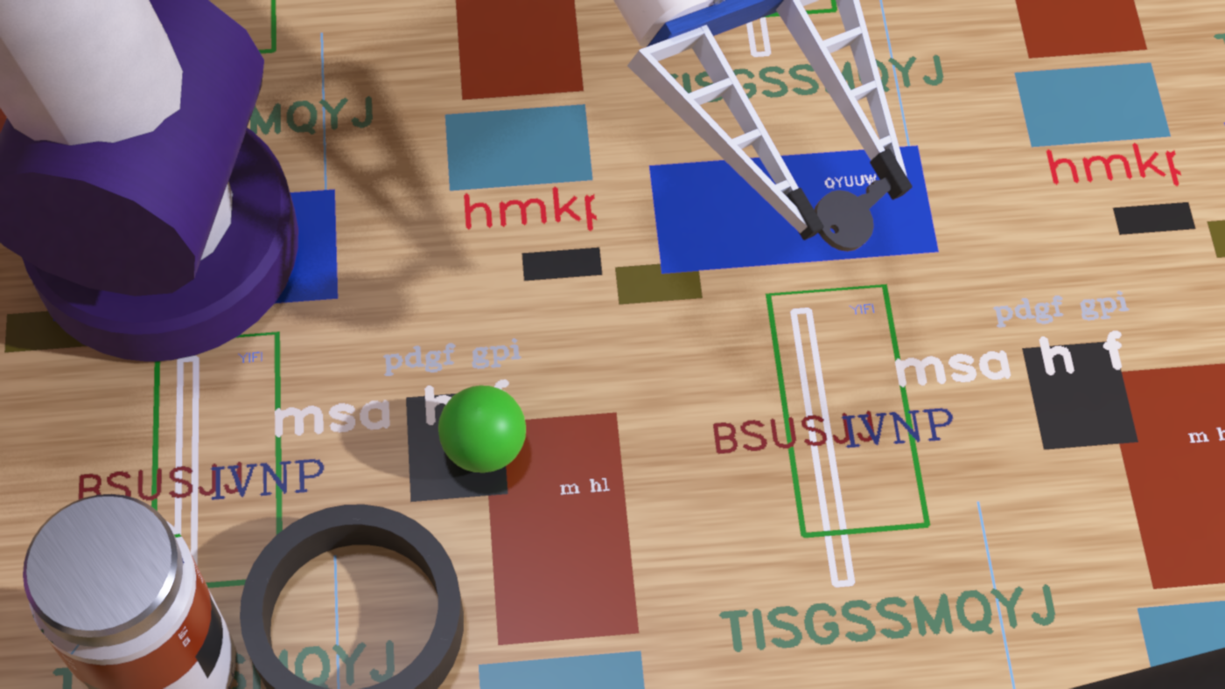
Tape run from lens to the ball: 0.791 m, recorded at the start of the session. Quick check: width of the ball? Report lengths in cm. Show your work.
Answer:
Depth ≈ 79.1 cm (given)
Endpoints: (438, 429), (525, 429)
Size in pixels = 525 − 438 = 87 px
Focal length ≈ 1970 px
Physical size = depth × size in pixels ÷ focal length = 79.1 × 87 ÷ 1970 = 3.5 cm
